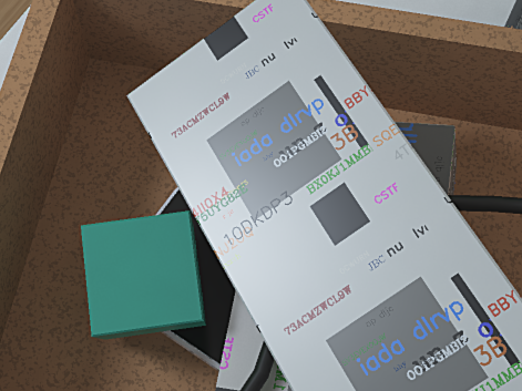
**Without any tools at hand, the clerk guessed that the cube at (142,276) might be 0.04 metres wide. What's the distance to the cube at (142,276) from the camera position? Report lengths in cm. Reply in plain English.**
Maybe 38.8 centimeters.

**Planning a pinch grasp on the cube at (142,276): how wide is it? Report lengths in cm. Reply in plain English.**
4.7 centimeters

